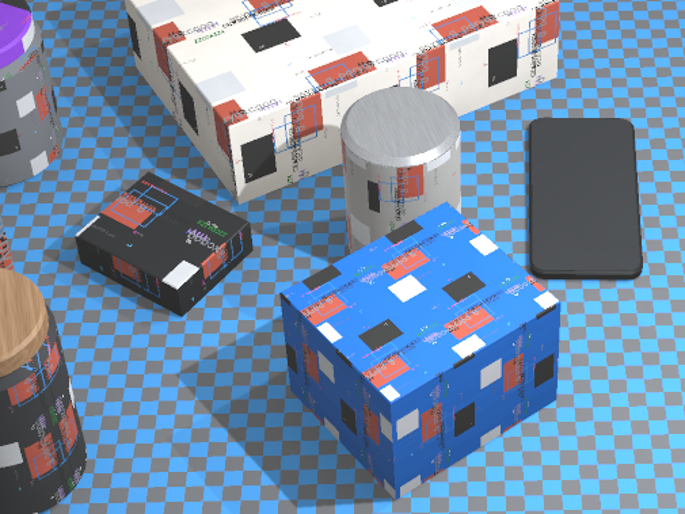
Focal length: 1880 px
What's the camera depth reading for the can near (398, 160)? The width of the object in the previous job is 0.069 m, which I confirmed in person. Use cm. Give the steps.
Actual size: about 7.2 cm
Edges: (343, 172), (459, 163)
Apparent size = sqrt((459 - 343)^2 + (172 - 163)^2) = 116 px
Depth = focal length * actual size / apparent size = 1880 * 7.2 / 116 = 116.7 cm
